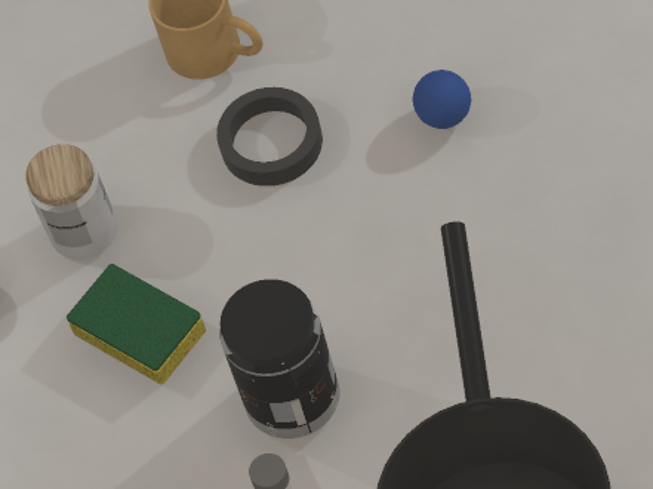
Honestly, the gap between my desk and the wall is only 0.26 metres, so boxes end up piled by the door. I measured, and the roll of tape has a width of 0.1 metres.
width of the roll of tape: 0.1 metres
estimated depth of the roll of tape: 2.45 metres
